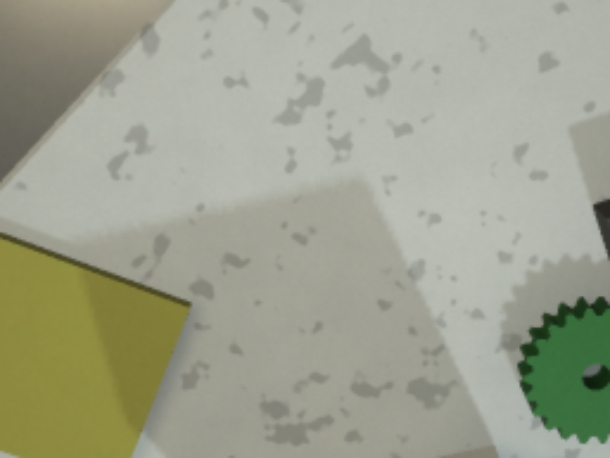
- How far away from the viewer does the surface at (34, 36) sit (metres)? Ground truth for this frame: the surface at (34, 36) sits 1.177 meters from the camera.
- 1.177 meters
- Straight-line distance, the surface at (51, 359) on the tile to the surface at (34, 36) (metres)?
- roughly 0.936 meters
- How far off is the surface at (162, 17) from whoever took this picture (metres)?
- roughly 0.291 meters
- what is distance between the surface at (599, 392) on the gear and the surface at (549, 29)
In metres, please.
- roughly 0.118 meters
